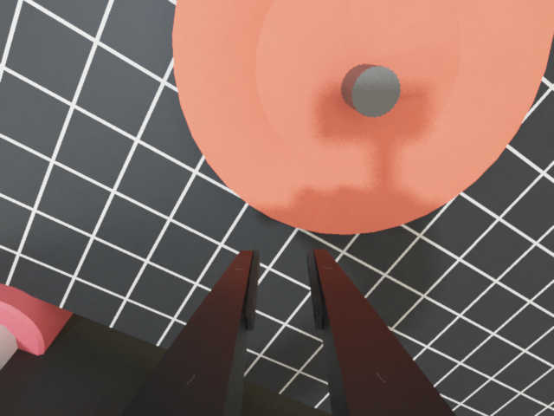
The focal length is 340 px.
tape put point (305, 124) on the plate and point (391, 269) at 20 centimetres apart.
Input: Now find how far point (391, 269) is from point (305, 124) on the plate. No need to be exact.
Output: 20 centimetres.
